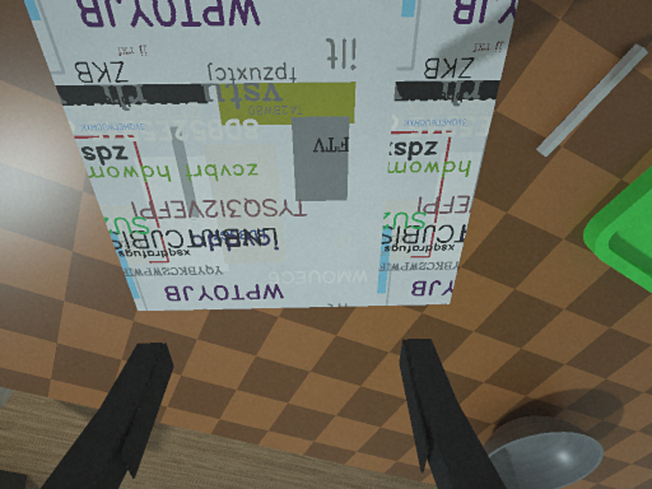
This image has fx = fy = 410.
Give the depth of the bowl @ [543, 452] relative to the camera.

Approximately 381 mm

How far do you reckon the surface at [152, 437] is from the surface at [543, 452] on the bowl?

Approximately 1834 mm

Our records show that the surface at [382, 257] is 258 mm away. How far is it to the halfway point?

129 mm

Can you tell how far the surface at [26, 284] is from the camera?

Approximately 263 mm

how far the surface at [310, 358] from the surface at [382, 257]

Approximately 106 mm

